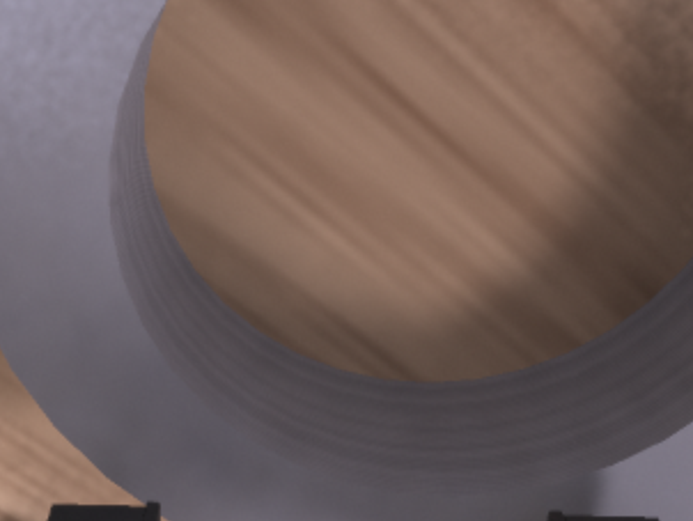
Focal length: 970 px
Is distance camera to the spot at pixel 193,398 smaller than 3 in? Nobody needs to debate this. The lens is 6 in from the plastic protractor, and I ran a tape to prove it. No.
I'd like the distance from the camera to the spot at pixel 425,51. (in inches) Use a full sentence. In camera coordinates, the spot at pixel 425,51 has a depth of 4.6 in.
